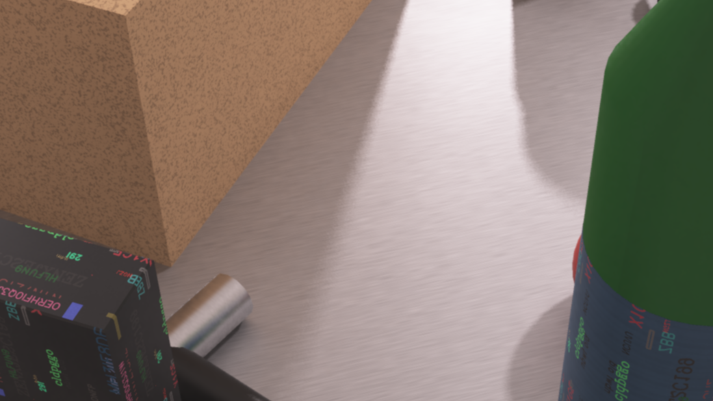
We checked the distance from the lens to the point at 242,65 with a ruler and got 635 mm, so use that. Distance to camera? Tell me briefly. Along the camera's viewing axis, the point at 242,65 is 635 mm out.
